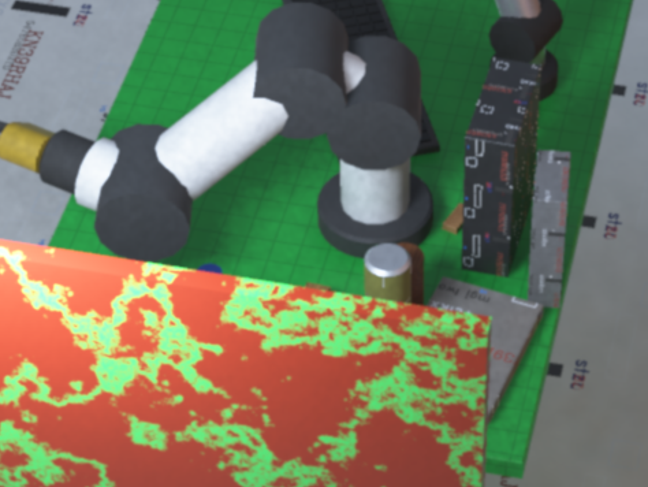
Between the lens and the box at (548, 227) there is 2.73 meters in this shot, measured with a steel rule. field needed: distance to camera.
2.73 meters
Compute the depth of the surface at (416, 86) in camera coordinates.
2.78 meters
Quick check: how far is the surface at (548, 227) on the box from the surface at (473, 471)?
0.66 meters
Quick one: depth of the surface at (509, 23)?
3.01 meters
